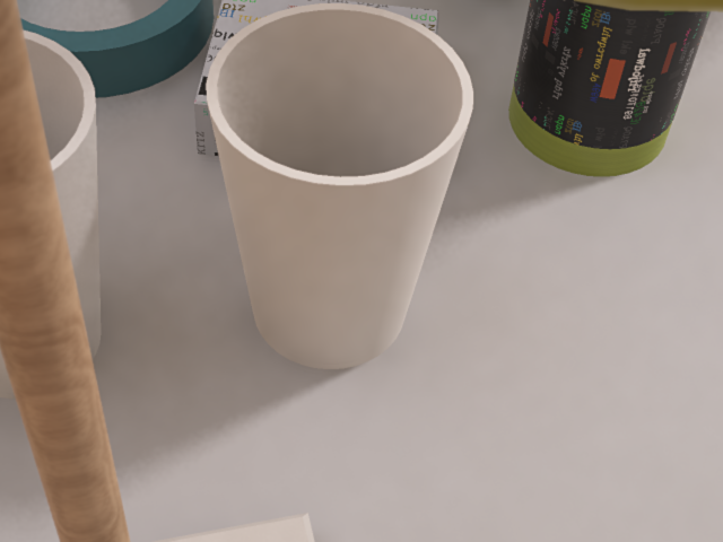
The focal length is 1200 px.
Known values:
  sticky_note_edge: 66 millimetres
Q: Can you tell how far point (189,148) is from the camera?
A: 461 millimetres
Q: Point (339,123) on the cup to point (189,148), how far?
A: 93 millimetres
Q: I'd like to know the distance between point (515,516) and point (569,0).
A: 174 millimetres
